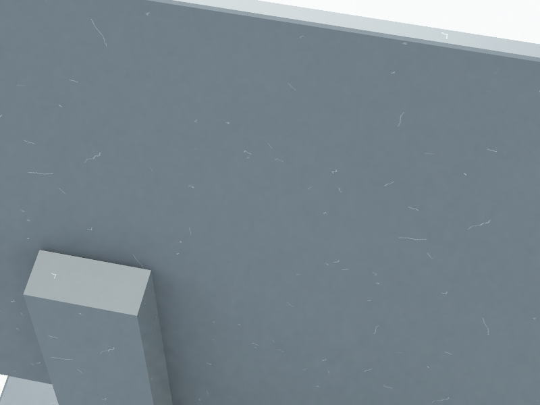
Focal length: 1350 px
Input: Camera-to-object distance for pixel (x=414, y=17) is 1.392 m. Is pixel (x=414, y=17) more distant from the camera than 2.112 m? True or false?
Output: false
